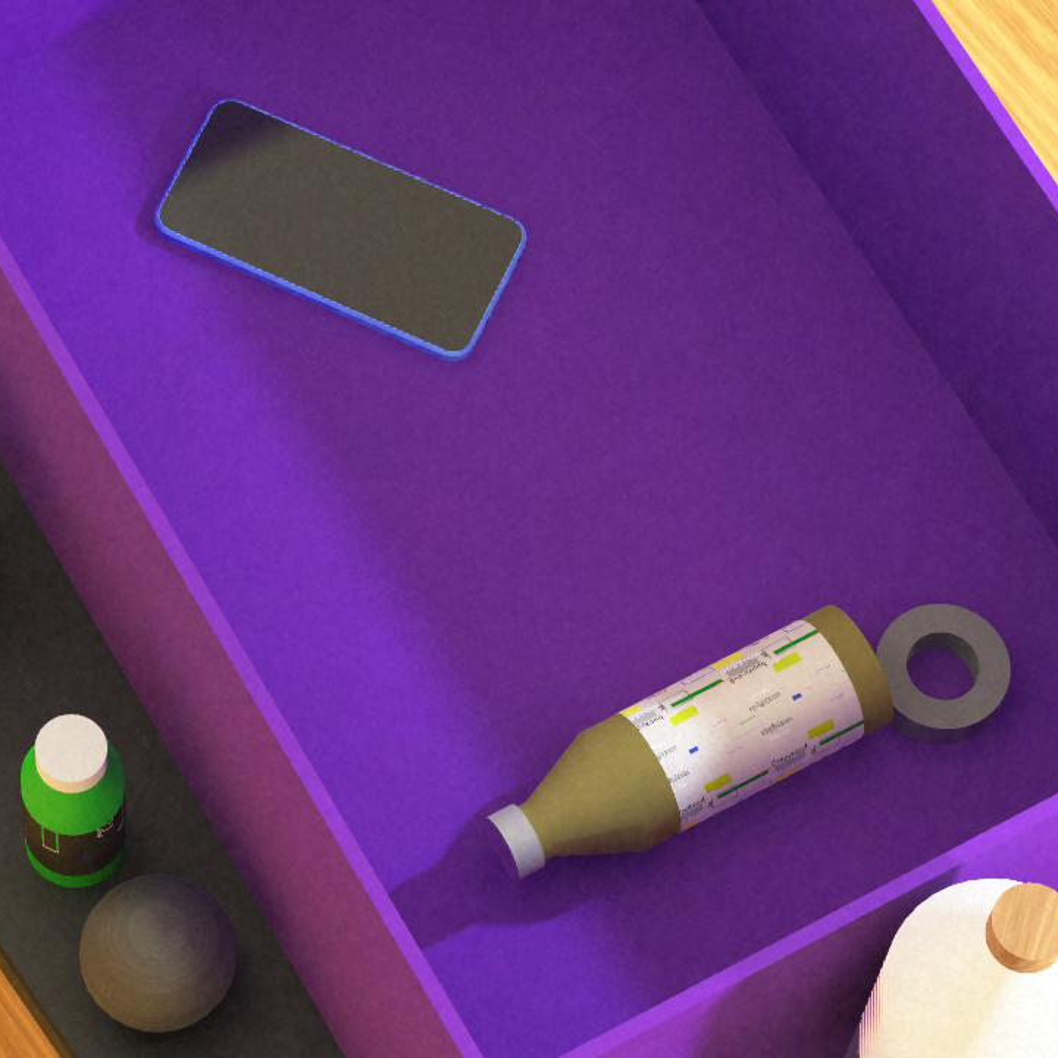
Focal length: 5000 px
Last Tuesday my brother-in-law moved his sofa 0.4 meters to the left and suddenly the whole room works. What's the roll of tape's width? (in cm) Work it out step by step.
Distance from the camera ≈ 218.6 cm
Edge pixels: (890, 684), (1009, 658)
Apparent size = √((1009 − 890)² + (684 − 658)²) = 122 px
True size = distance from the camera × apparent size / focal length = 218.6 × 122 / 5000 = 5.3 cm
